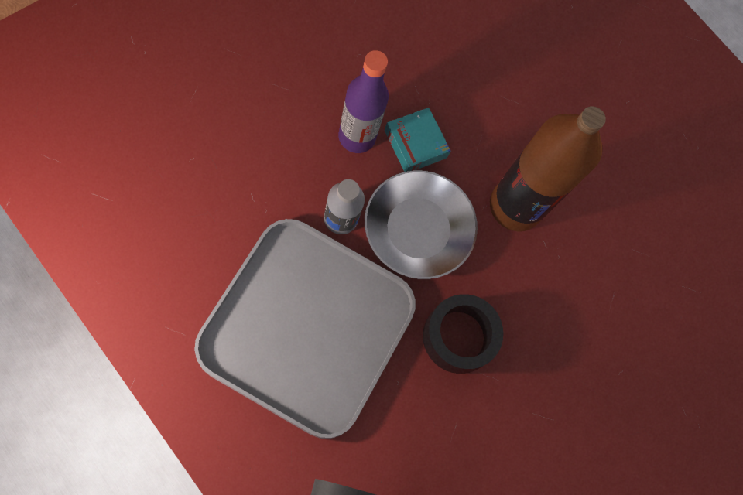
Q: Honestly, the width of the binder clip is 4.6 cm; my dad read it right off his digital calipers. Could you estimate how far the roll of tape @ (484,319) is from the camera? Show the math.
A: Real span ≈ 11.6 cm
Edges: (434, 362), (491, 306)
Span in pixels = √((491 - 434)² + (362 - 306)²) = 80 px
Focal length ≈ 790 px
Distance from the camera = focal length · real span / span in pixels = 790 · 11.6 / 80 = 114.5 cm
